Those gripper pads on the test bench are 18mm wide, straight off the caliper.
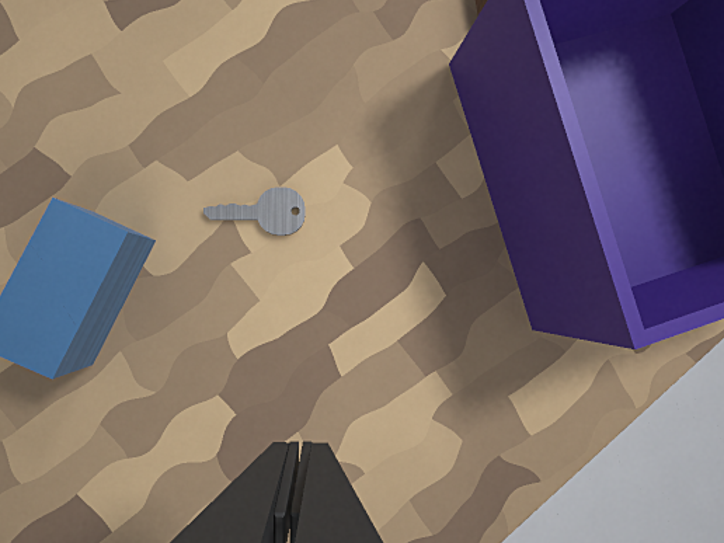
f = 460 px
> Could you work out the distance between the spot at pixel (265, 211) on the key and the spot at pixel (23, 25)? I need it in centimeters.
13.7 cm
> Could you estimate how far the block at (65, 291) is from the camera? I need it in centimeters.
17.1 cm
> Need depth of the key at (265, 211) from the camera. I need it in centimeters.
20.9 cm
